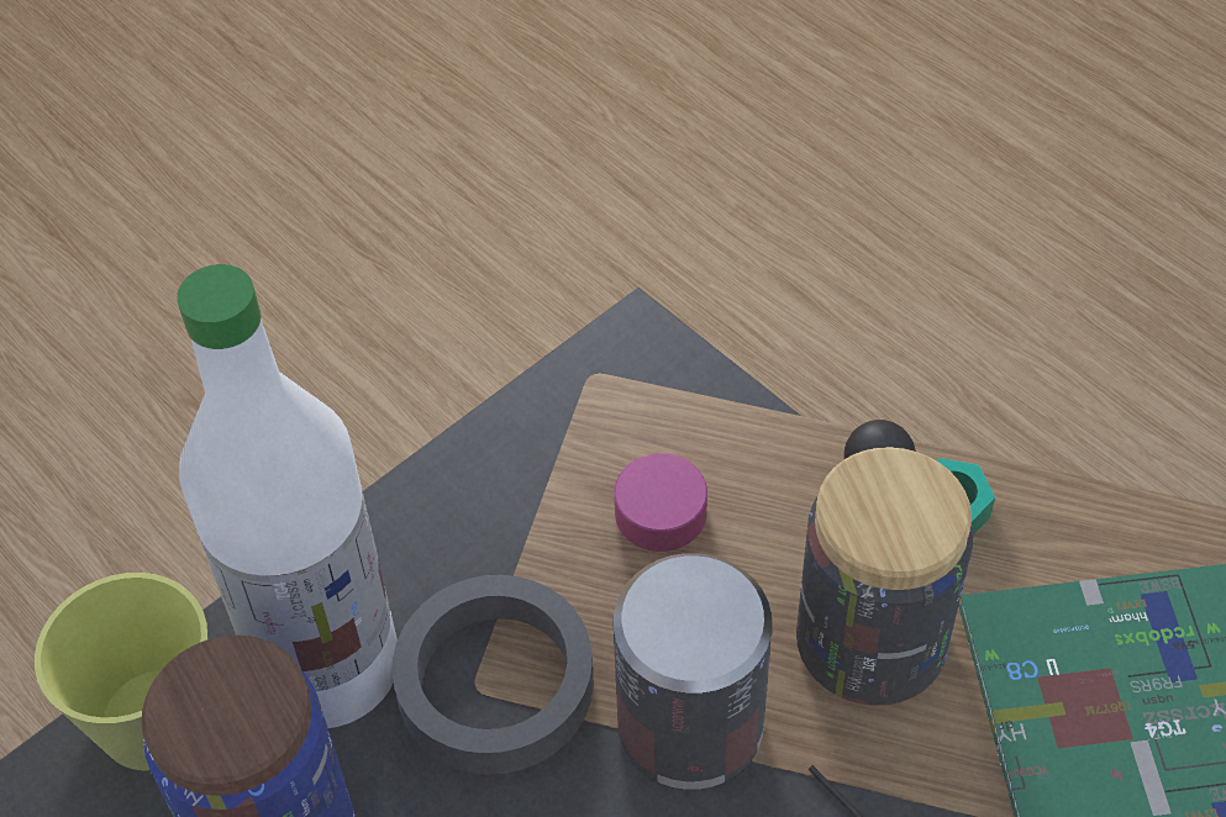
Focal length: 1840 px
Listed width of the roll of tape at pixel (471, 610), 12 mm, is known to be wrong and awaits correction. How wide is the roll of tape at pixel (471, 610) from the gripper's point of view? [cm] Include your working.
Distance ≈ 92.8 cm
Edges: (393, 675), (593, 675)
Span in the image = 593 − 393 = 200 px
Actual span = distance × span in the image / focal length = 92.8 × 200 / 1840 = 10.1 cm
